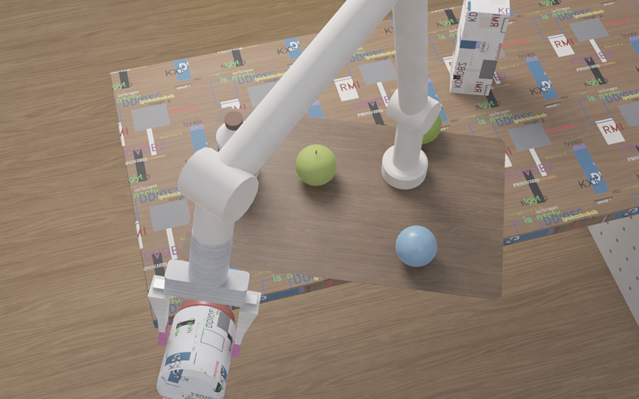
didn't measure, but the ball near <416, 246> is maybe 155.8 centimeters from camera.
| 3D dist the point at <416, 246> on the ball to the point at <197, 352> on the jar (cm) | 42.2 |
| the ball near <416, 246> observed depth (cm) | 133 |
